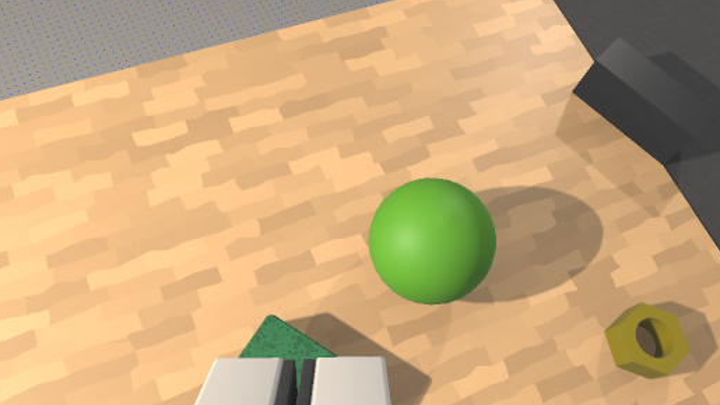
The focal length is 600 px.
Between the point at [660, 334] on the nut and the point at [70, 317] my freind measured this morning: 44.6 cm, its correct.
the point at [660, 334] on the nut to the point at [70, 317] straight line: 44.6 cm
